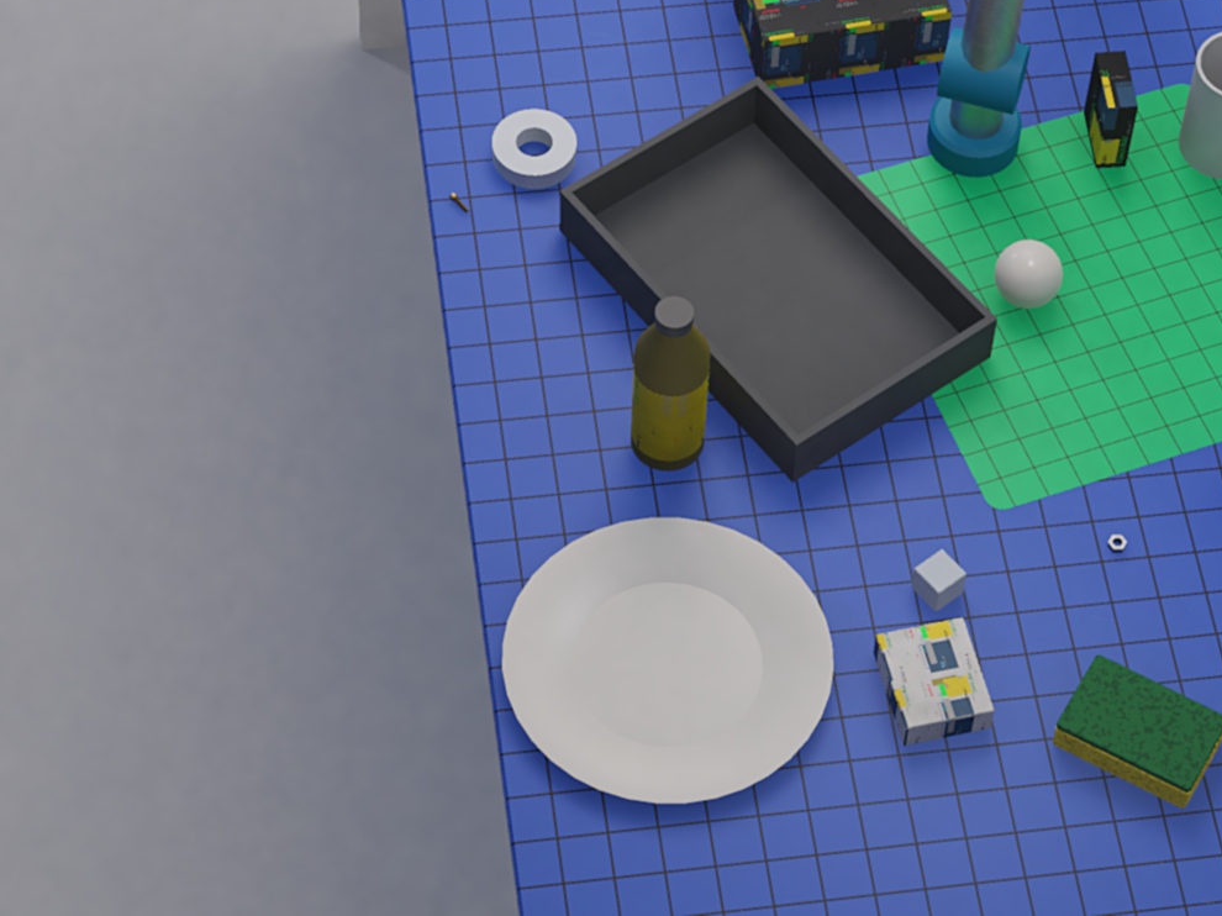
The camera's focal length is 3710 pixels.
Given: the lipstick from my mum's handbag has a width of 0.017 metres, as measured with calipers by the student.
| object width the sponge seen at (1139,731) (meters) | 0.08 |
